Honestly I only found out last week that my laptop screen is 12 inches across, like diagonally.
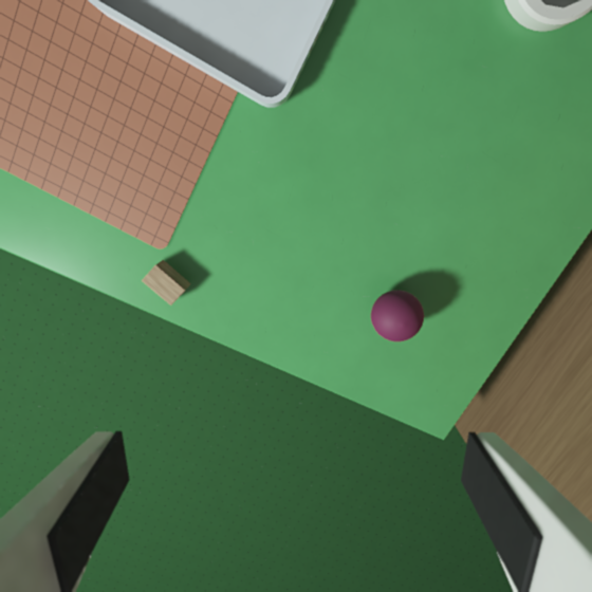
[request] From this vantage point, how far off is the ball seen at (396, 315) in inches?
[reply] 16 inches.
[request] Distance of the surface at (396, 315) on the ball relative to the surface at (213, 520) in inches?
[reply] 66 inches.
